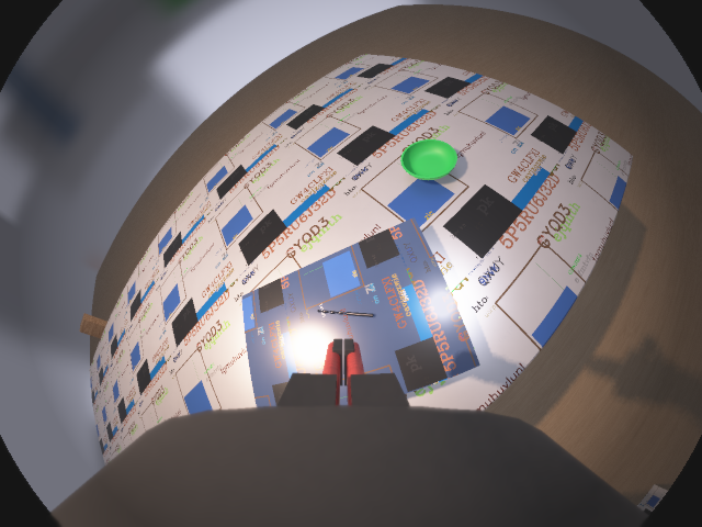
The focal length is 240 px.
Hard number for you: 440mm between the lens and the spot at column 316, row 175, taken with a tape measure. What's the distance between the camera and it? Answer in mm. 440
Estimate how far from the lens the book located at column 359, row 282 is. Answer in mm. 289
